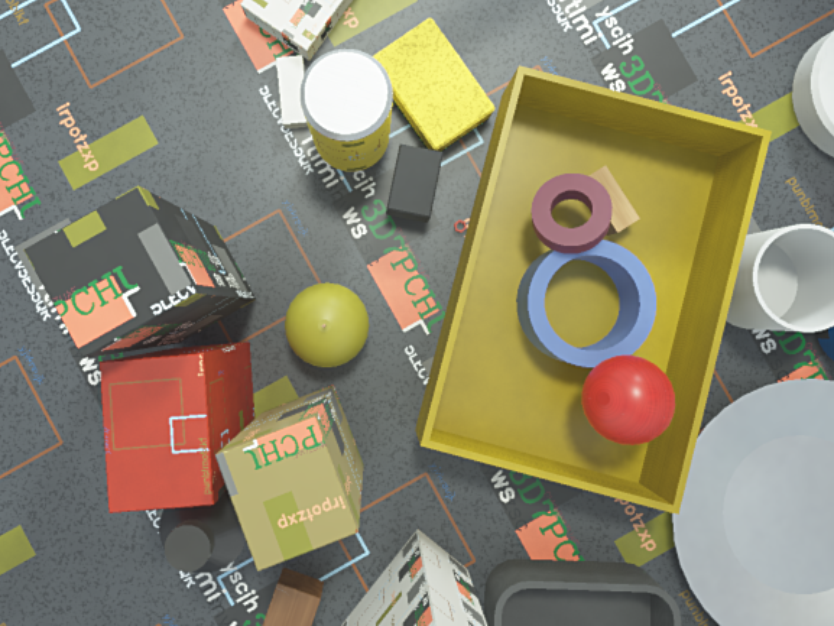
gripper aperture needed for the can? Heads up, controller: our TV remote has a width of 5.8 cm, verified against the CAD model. Approximately 6.2 cm.
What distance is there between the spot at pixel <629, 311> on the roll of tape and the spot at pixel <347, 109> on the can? approx 28.5 cm
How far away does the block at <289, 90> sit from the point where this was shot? 61.6 cm or so.
